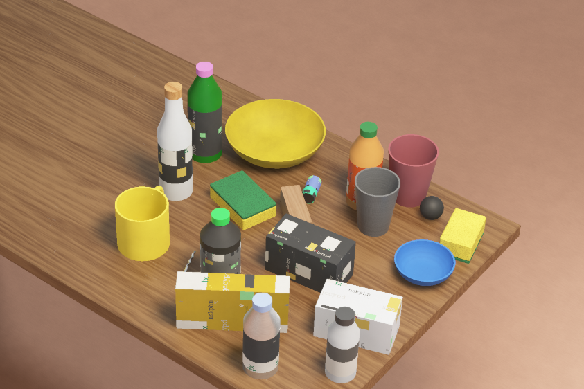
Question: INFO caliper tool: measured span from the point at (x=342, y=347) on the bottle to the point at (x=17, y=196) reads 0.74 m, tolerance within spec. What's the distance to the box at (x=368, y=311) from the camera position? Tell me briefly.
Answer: The depth is 2.4 m.

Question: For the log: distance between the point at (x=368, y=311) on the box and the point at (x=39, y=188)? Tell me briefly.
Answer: It comes to 0.7 m.

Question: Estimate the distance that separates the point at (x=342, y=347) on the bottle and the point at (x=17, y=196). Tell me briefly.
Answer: According to the information above, 0.74 m.

